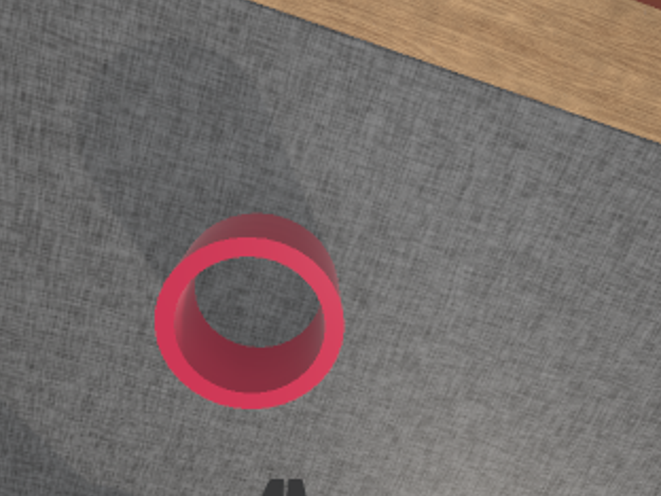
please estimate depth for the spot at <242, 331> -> approx. 304 millimeters
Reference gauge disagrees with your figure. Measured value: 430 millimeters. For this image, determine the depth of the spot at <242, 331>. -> 430 millimeters
